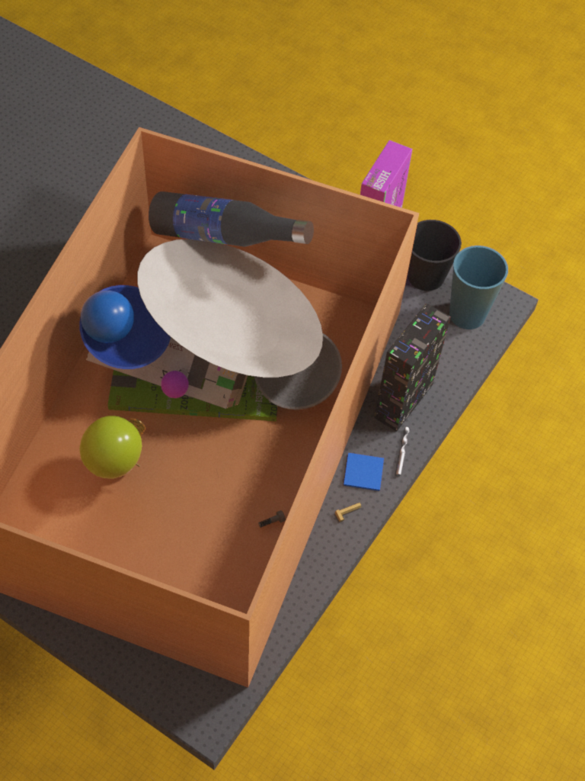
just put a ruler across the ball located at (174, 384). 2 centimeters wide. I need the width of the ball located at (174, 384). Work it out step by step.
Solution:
True span ≈ 2.0 cm (as stated)
So the width is 2.0 cm.
